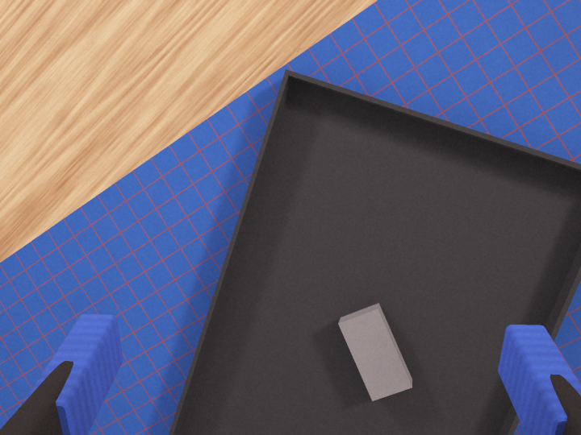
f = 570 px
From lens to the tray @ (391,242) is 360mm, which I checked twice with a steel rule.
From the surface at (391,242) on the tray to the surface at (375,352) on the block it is 70mm.
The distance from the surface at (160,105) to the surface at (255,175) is 87mm.
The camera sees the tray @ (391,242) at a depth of 360mm.
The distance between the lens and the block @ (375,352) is 355mm.
